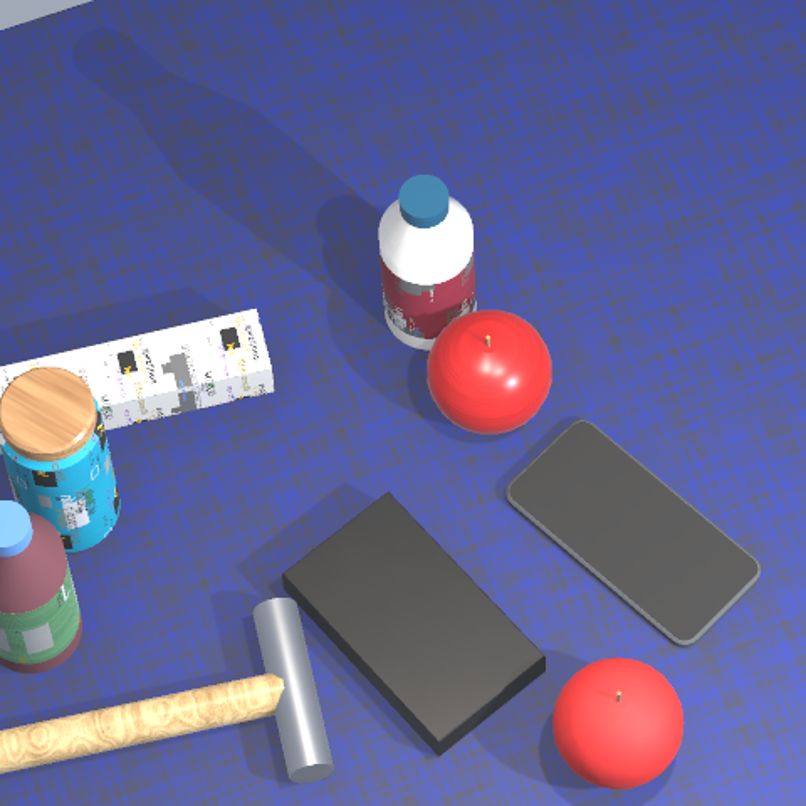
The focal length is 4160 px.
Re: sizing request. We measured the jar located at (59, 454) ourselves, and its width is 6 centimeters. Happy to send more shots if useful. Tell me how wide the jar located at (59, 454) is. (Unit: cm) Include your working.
True span = 6.0 cm (your figure)
There's nothing to calculate: the width is 6.0 cm.
